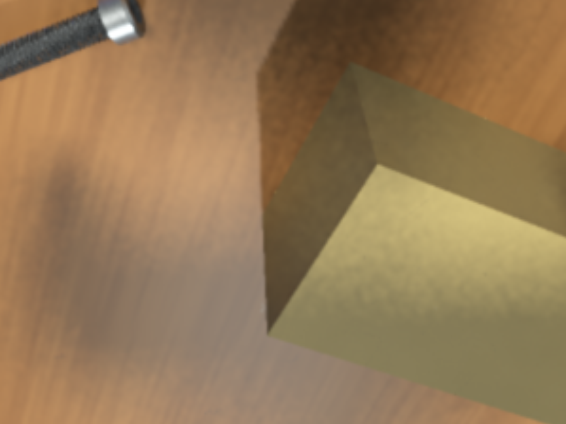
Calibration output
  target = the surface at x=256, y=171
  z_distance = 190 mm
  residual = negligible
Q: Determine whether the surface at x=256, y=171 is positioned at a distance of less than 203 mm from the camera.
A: Yep
